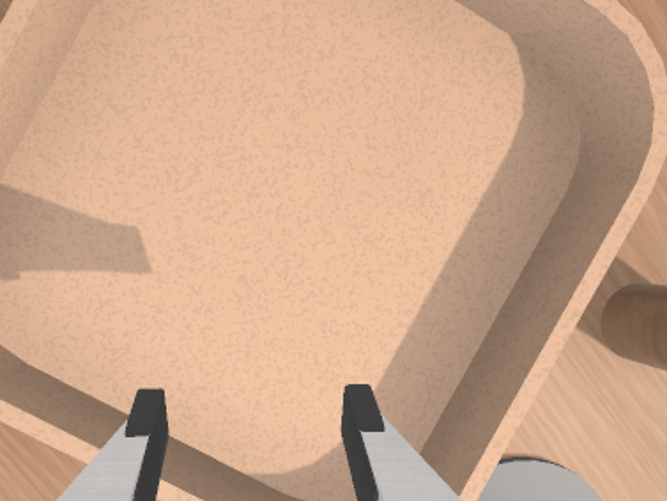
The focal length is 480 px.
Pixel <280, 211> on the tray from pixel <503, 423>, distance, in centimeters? 12.6
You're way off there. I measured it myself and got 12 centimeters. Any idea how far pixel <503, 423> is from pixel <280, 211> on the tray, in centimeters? 12
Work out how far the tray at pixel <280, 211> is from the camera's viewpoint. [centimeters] 20.5
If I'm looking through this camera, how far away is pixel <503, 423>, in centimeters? 19
